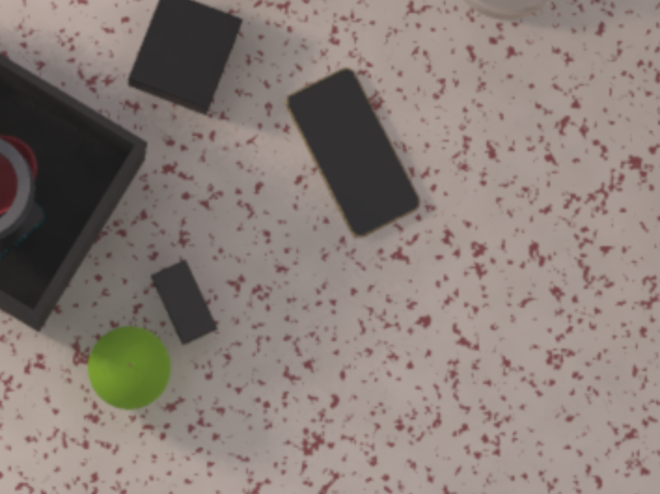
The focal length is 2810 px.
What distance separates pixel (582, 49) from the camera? 2.81 meters
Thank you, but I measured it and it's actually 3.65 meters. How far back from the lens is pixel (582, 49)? 3.65 meters
